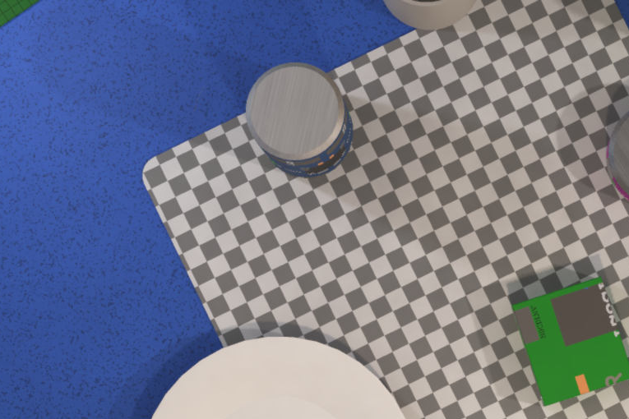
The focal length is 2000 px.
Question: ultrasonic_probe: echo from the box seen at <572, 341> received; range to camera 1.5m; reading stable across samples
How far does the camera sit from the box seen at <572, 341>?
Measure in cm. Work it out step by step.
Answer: Distance from the camera = 150.0 cm (given)
So the depth is 150.0 cm.
